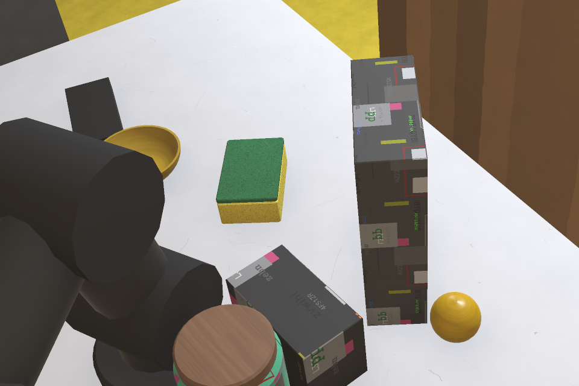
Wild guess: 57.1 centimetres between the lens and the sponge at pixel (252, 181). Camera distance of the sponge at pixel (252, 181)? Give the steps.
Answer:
Actual size ≈ 7.5 cm
Opposite edges: (219, 180), (284, 180)
Size in the image = 284 - 219 = 65 px
Focal length ≈ 790 px
Depth = focal length * actual size / size in the image = 790 * 7.5 / 65 = 91.2 cm
